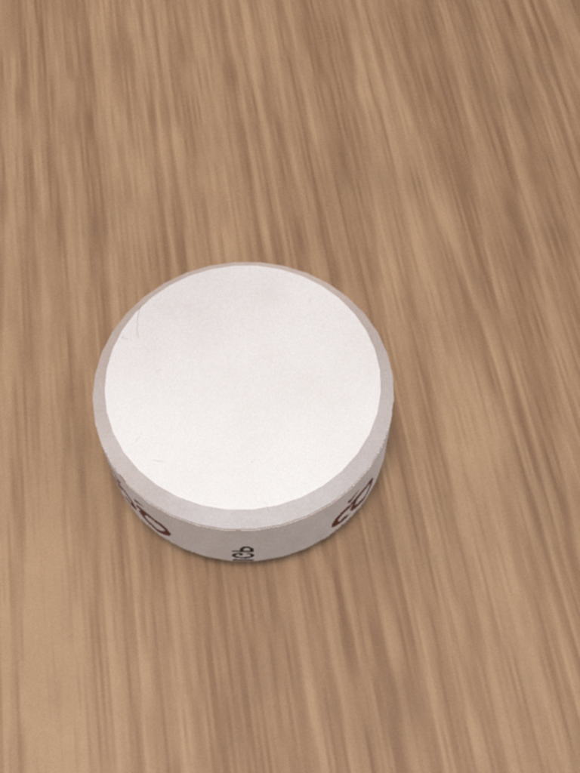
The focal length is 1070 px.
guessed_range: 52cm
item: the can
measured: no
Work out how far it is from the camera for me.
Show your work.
Real span ≈ 8.3 cm
Opposite edges: (94, 386), (387, 435)
Span in the image = √((387 − 94)² + (435 − 386)²) = 297 px
Depth = focal length × real span ÷ span in the image = 1070 × 8.3 ÷ 297 = 29.9 cm
